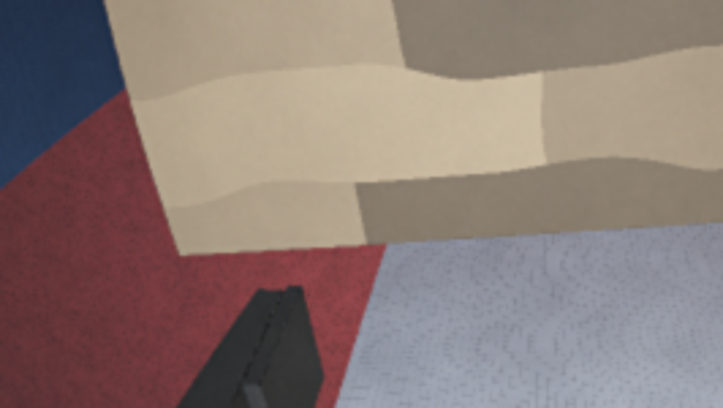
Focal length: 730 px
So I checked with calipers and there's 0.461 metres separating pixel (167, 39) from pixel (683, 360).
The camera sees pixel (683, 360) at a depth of 0.539 metres.
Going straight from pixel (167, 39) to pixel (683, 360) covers 0.461 metres.
